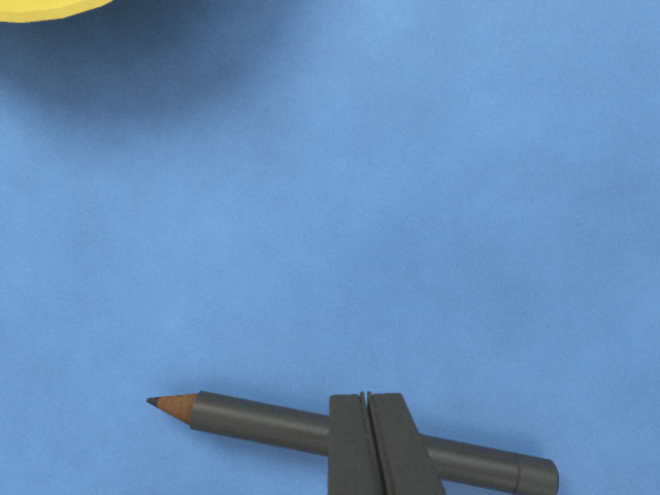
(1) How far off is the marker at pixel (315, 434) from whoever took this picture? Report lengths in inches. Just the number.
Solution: 6.9
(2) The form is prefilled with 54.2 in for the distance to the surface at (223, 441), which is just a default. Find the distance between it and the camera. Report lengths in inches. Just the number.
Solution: 7.5
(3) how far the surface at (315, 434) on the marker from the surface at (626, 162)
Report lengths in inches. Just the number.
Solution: 5.6
